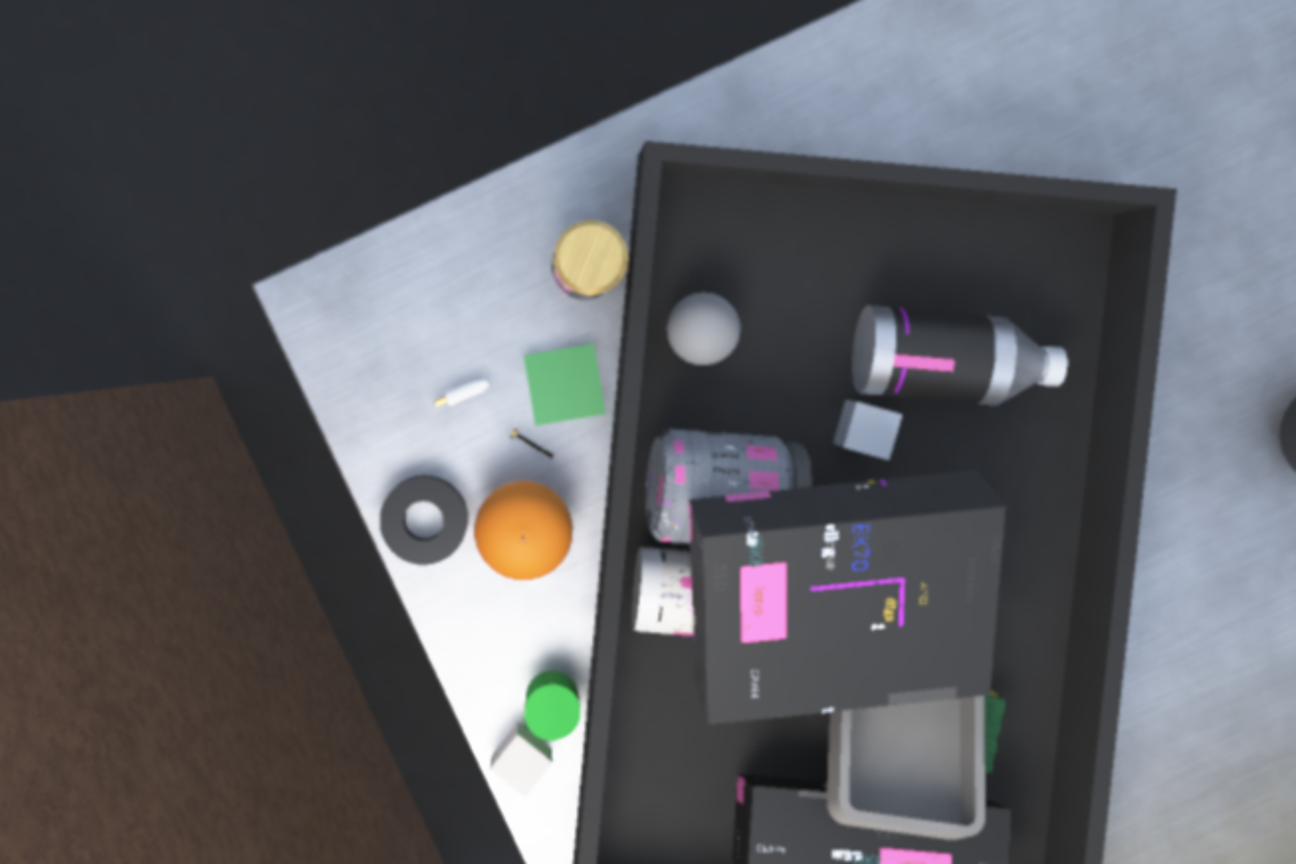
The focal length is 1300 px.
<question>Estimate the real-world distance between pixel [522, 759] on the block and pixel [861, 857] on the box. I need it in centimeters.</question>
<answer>26.9 cm.</answer>
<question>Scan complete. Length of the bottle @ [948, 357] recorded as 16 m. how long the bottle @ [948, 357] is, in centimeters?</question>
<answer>About 16 cm, going by the photo. Is 16 m a typo?</answer>
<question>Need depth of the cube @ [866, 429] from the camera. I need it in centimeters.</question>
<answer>101.6 cm.</answer>
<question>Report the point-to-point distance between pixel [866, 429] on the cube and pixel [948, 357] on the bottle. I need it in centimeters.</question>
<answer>8.3 cm.</answer>
